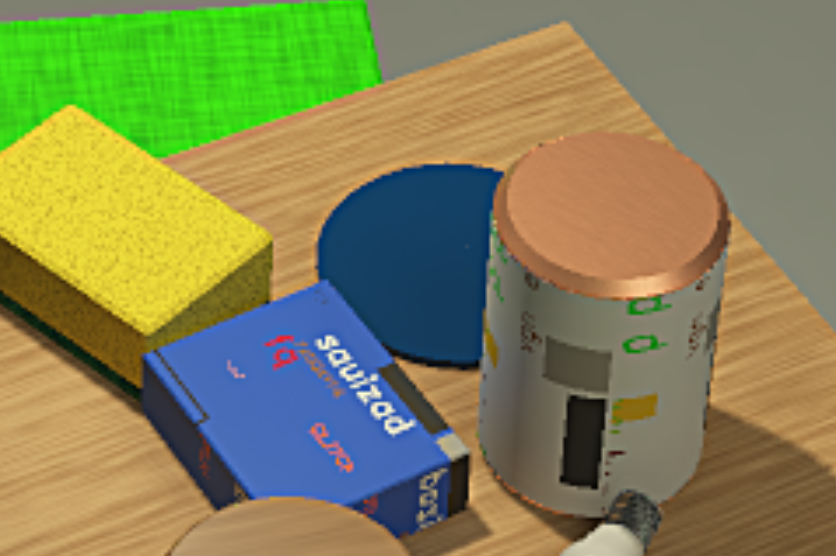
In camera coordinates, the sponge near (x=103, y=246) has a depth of 126cm.
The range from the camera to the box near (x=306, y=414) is 121.1cm.
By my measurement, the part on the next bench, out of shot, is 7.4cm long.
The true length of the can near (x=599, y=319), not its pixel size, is 12.6cm.
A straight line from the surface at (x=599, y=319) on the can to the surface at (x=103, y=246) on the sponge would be 18.8cm long.
